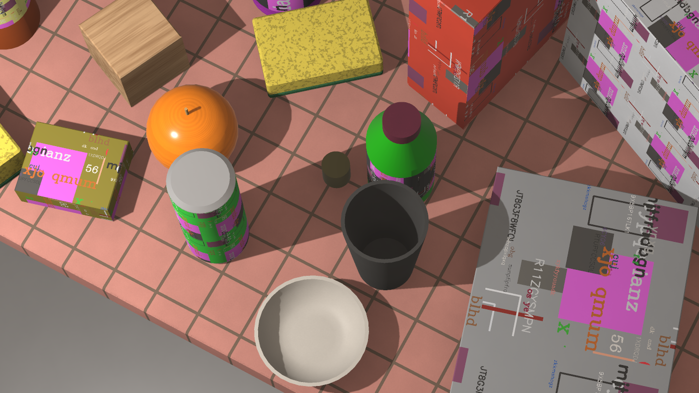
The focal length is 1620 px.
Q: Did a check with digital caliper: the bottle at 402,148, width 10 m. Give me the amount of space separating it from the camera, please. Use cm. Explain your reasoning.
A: 10 m can't be right, so I'll go by the picture.
True size ≈ 5.5 cm
Opposite edges: (366, 148), (436, 153)
Size in the image = √((436 − 366)² + (153 − 148)²) = 70 px
Distance = focal length × true size ÷ size in the image = 1620 × 5.5 ÷ 70 = 127.3 cm
